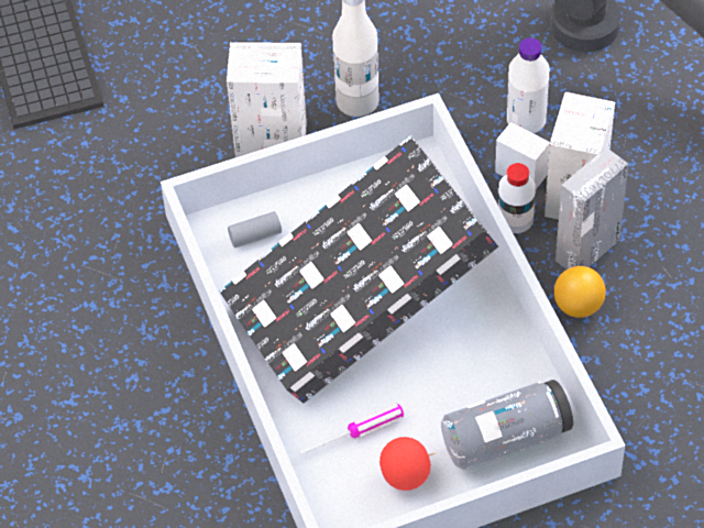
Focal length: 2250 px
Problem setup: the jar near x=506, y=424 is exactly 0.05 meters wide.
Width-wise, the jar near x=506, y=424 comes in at 0.05 meters.
